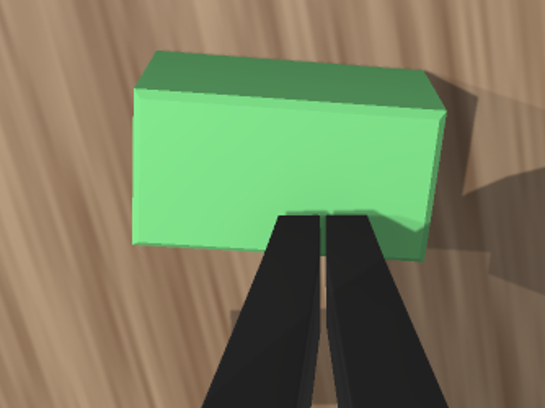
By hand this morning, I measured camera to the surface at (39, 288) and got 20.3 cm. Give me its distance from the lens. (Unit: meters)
0.203 metres.

